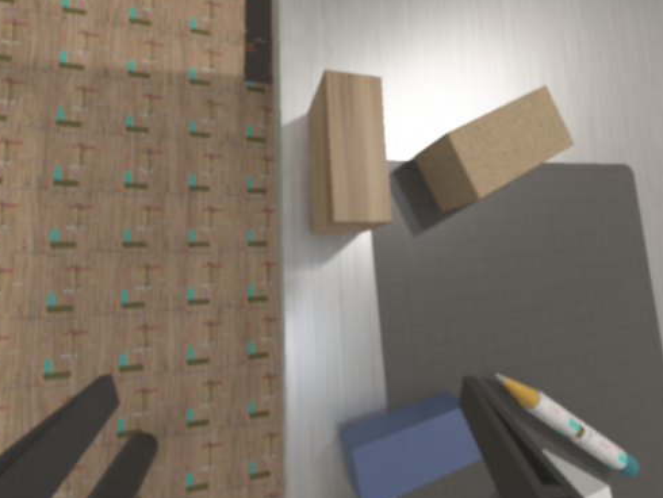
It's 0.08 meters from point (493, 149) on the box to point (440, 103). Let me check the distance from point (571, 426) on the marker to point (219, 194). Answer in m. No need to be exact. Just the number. 1.14
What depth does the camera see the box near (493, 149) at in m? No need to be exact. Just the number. 0.24
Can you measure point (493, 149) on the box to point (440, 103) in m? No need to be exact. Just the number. 0.08
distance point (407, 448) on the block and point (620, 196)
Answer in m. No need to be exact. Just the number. 0.35
